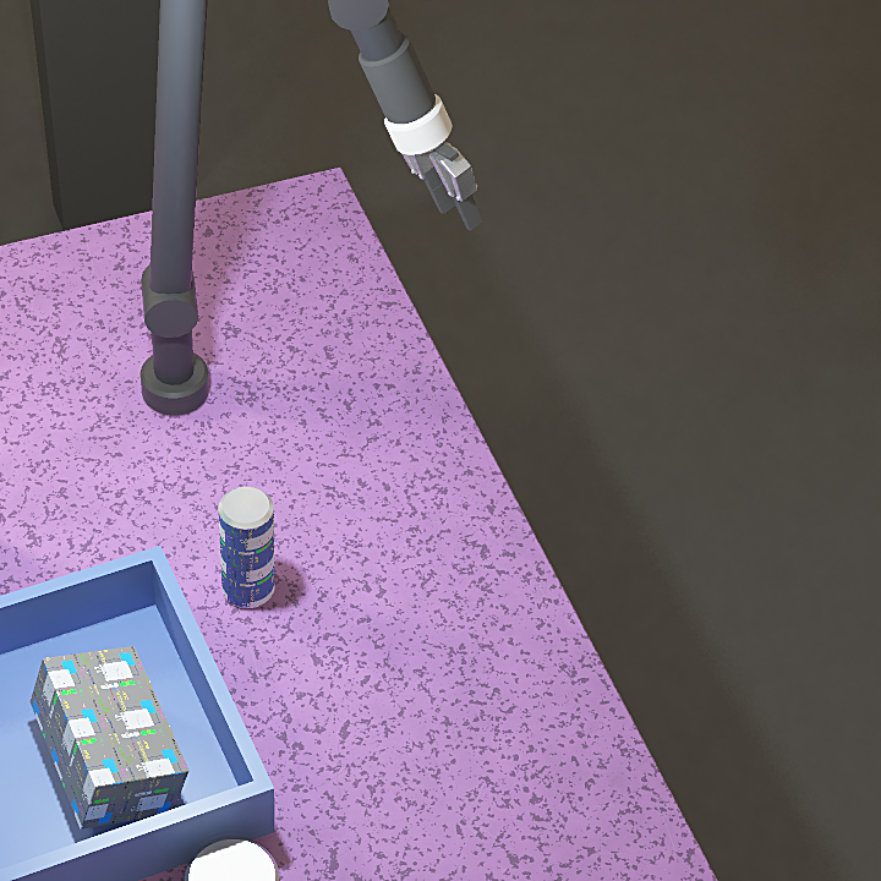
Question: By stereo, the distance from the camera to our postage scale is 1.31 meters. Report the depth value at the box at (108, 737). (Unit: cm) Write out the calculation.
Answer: True span ≈ 11.0 cm
Edge pixels: (51, 756), (163, 712)
Span in pixels = √((163 - 51)² + (756 - 712)²) = 120 px
Focal length ≈ 2220 px
Distance = focal length × true span / span in pixels = 2220 × 11.0 / 120 = 203.5 cm
